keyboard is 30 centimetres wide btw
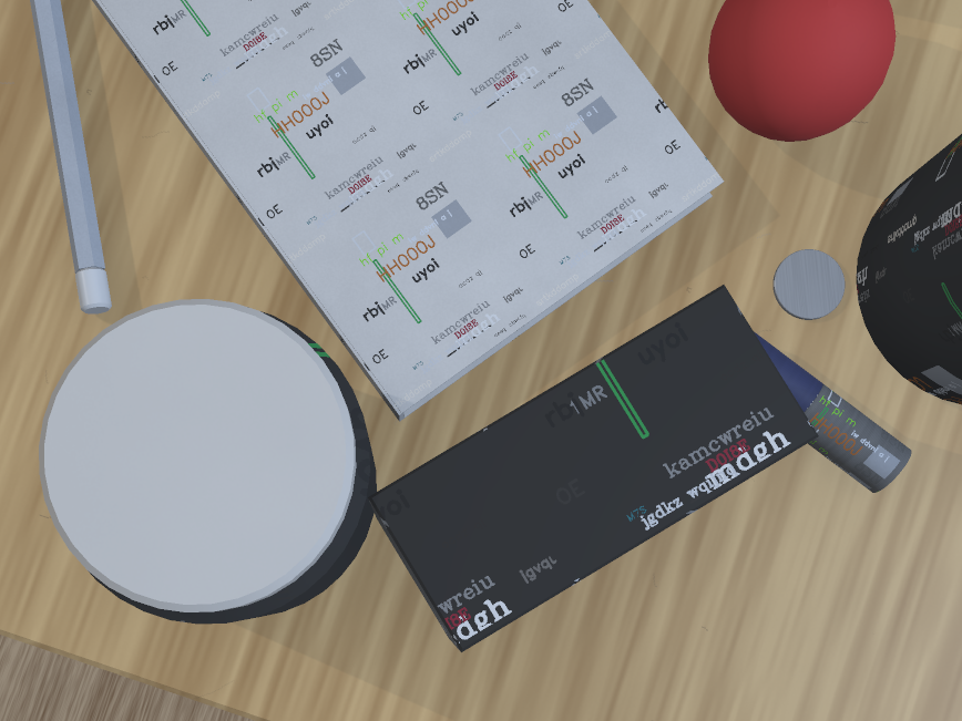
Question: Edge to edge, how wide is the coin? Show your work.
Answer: Depth ≈ 39.1 cm
Edges: (773, 284), (843, 284)
Size in pixels = 843 - 773 = 70 px
Focal length ≈ 1150 px
Actual size = depth * size in pixels / focal length = 39.1 * 70 / 1150 = 2.4 cm
